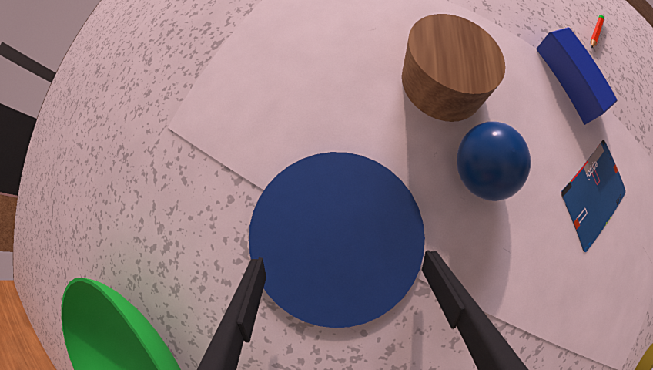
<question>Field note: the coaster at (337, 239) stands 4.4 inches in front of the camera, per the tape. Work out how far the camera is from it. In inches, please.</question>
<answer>It's 4.4 inches, as stated.</answer>
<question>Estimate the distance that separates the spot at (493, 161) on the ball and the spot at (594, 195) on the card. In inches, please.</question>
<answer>4.1 inches</answer>
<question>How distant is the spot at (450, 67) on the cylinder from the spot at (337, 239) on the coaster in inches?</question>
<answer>3.6 inches</answer>
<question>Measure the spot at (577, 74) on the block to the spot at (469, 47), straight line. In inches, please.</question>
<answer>I get 3.5 inches.</answer>
